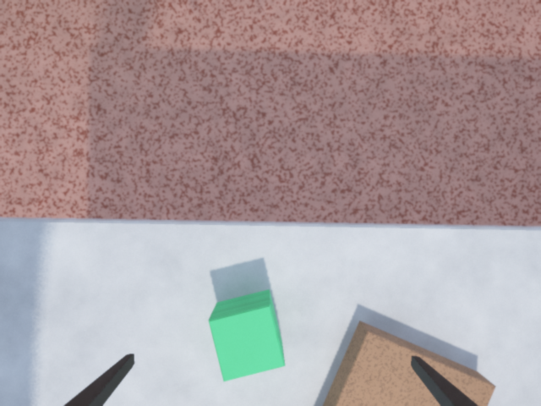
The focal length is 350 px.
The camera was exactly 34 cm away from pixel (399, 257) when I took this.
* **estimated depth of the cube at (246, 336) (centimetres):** 29
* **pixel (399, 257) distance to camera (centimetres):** 34
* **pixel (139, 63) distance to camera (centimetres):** 121
